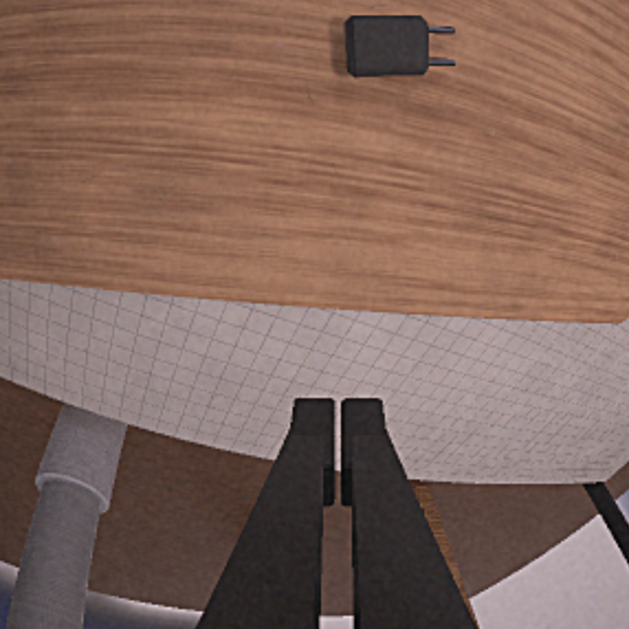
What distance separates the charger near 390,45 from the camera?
174 mm
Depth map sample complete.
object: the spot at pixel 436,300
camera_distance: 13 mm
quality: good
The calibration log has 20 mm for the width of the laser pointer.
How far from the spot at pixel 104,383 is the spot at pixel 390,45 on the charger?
319 mm
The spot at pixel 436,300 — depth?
It looks closer to 290 mm, so I'd double-check that 13 mm.
